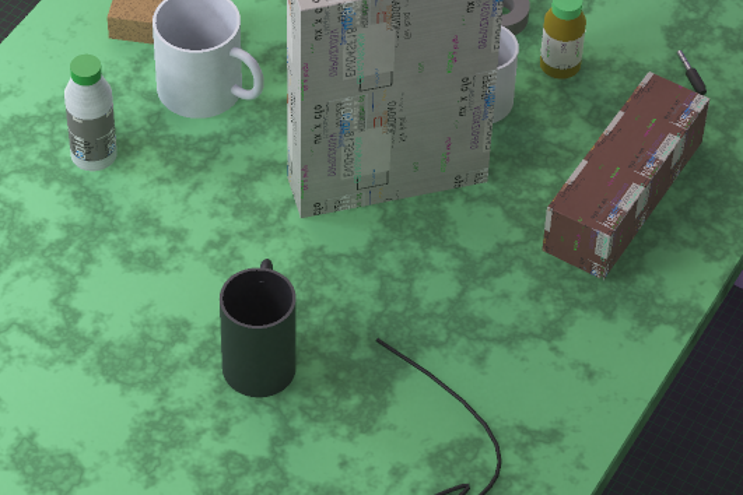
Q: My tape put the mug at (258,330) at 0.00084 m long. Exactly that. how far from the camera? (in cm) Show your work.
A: 0.00084 m can't be right, so I'll go by the picture.
Real size ≈ 12.3 cm
Opposite edges: (258, 267), (258, 396)
Apparent size = 396 - 267 = 129 px
Focal length ≈ 2520 px
Depth = focal length × real size / apparent size = 2520 × 12.3 / 129 = 240.3 cm
